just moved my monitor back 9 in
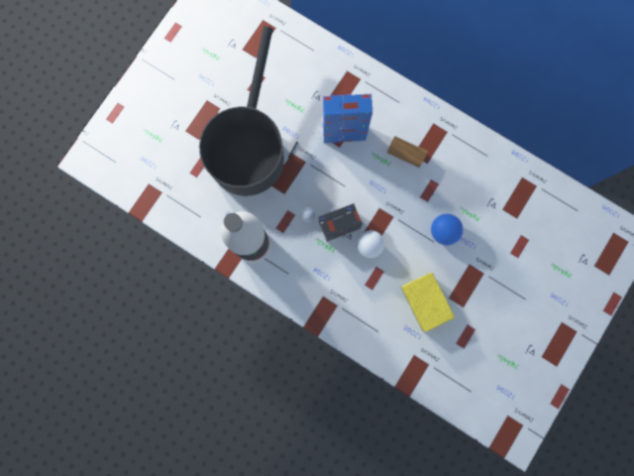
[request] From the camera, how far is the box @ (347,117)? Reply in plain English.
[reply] Its depth is about 43.9 in.
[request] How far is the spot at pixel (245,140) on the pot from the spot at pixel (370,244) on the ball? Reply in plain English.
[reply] roughly 14.2 in
